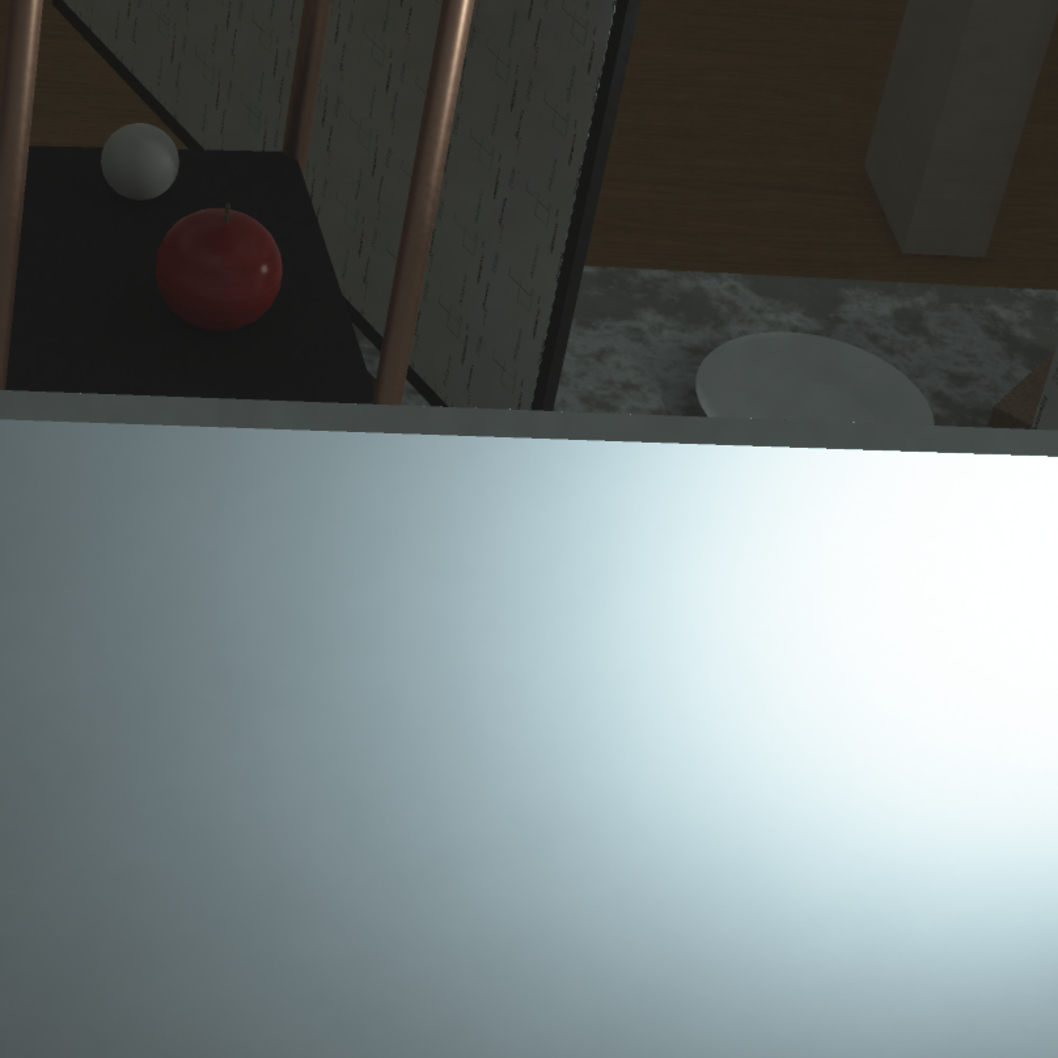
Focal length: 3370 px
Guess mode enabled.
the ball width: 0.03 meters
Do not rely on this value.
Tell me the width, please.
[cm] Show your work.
Depth ~ 173.7 cm
Edges: (112, 134), (167, 189)
Size in pixels = sqrt((167 - 112)**2 + (189 - 134)**2) = 78 px
Real size = depth * size in pixels / focal length = 173.7 * 78 / 3370 = 4.0 cm
